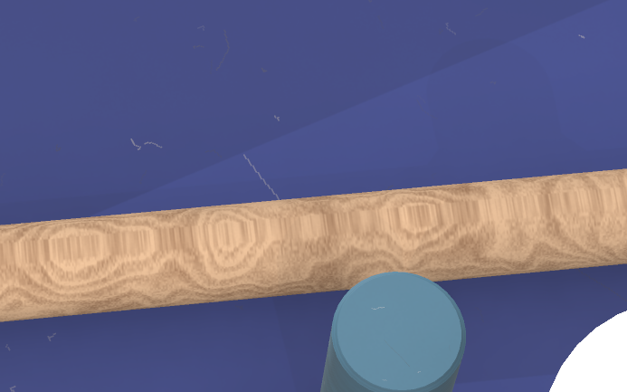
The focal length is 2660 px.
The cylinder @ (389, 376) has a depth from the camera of 0.61 m.
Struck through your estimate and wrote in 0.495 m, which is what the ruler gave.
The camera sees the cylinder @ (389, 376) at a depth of 0.495 m.
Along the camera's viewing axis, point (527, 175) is 0.587 m out.
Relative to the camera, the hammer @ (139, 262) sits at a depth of 0.551 m.
